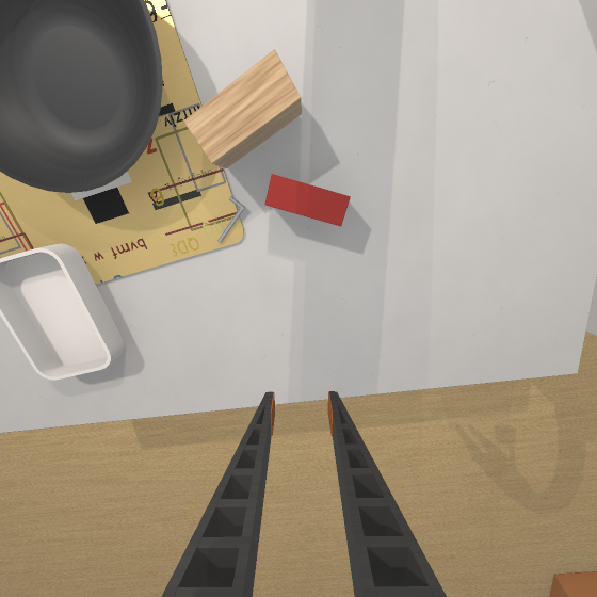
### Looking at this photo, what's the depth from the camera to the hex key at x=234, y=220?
Depth: 10.1 inches.

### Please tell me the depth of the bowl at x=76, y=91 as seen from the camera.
Somewhere near 8.9 inches.

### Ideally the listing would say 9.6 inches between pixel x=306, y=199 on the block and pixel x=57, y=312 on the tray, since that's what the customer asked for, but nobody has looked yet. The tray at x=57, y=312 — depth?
Maybe 11.4 inches.

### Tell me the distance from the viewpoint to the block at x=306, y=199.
About 8.8 inches.

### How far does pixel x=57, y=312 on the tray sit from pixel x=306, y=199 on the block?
I get 10.3 inches.

